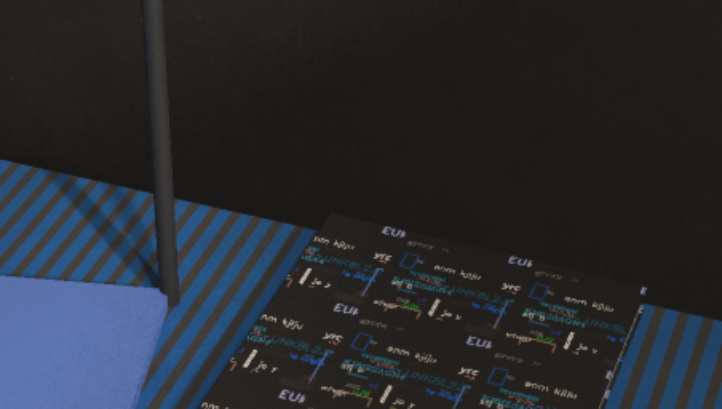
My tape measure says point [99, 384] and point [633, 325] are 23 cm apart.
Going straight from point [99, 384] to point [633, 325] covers 23 cm.
